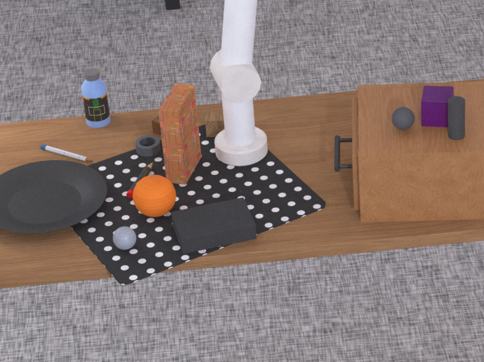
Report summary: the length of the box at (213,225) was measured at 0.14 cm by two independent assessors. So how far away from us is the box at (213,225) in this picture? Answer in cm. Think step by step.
0.14 cm can't be right, so I'll go by the picture.
True span ≈ 14.5 cm
Endpoints: (175, 233), (252, 217)
Span in the image = √((252 − 175)² + (233 − 217)²) = 79 px
Focal length ≈ 1760 px
Depth = focal length × true span / span in the image = 1760 × 14.5 / 79 = 323.0 cm
